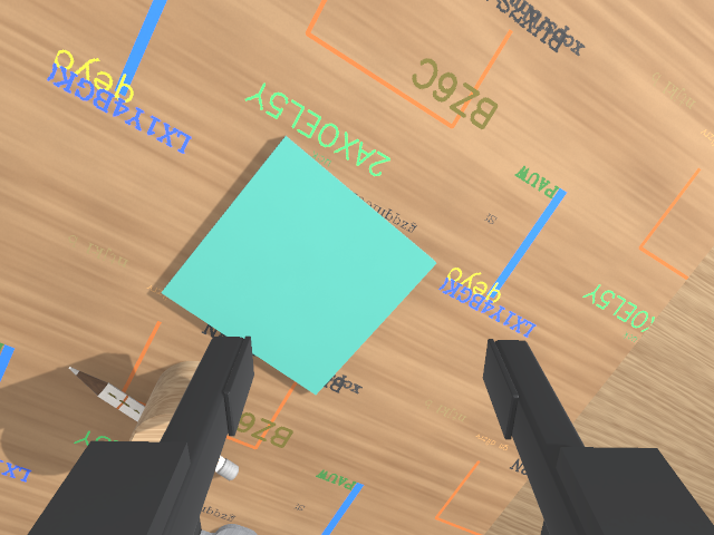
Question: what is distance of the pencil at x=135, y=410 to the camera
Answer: 0.245 m

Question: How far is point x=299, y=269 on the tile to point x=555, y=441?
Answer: 0.143 m

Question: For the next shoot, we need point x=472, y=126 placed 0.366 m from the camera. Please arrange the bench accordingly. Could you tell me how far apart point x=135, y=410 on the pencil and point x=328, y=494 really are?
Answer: 0.116 m

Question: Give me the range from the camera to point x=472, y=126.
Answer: 0.226 m

